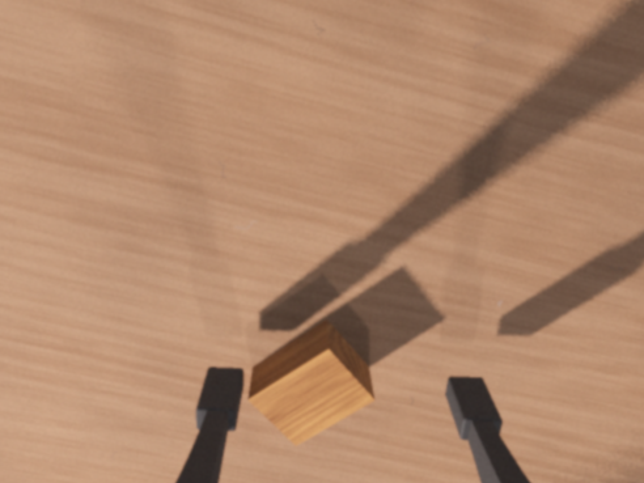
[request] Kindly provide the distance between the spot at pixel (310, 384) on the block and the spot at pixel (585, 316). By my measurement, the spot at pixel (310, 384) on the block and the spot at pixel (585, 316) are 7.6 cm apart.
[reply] It's 7.6 cm, as stated.
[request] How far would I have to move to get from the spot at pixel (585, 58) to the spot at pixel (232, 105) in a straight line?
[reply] Straight line: 7.7 cm.
